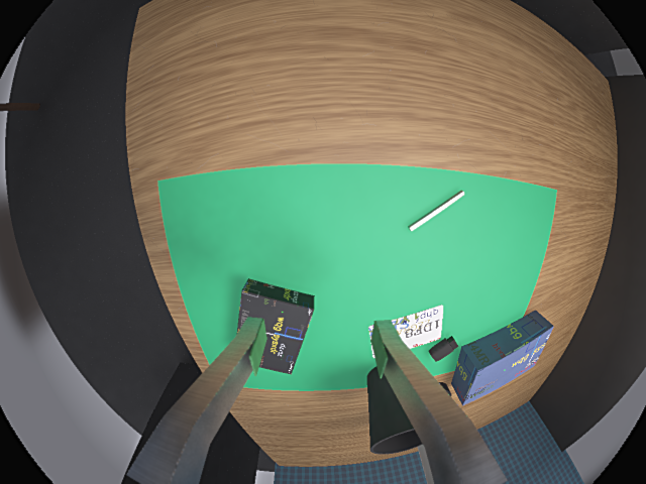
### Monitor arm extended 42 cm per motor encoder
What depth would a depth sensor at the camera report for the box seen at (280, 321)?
Maybe 18.6 cm.

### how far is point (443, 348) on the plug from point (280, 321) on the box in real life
Around 19.5 cm.

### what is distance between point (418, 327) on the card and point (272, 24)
About 33.1 cm, straight-line.

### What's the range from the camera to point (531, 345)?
19.4 cm from the camera.

